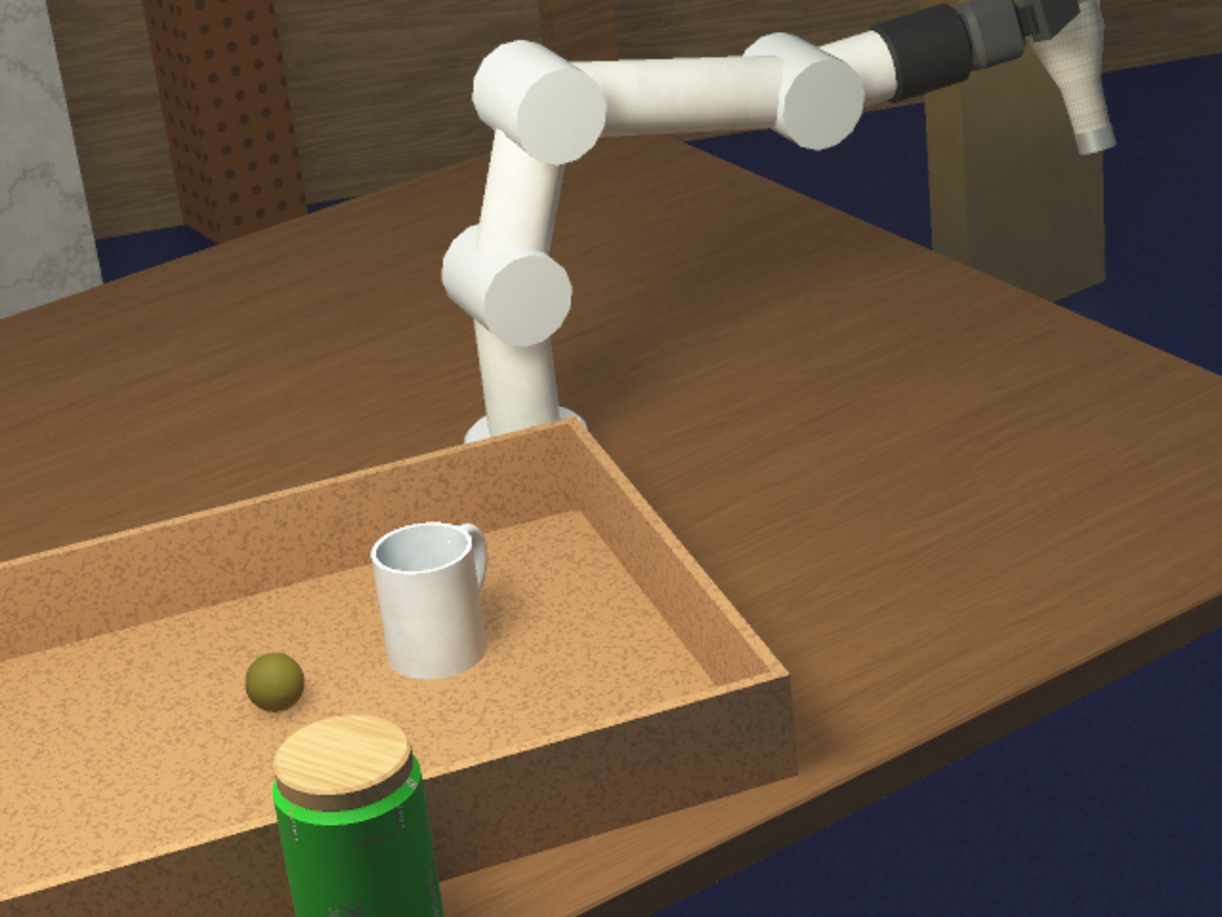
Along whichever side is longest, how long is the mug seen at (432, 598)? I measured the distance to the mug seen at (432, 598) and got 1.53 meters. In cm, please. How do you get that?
Distance = 153.0 cm (your figure)
Edges: (429, 524), (429, 679)
Size in pixels = 679 - 524 = 155 px
Focal length: about 2790 px
Real size = distance * size in pixels / focal length = 153.0 * 155 / 2790 = 8.5 cm
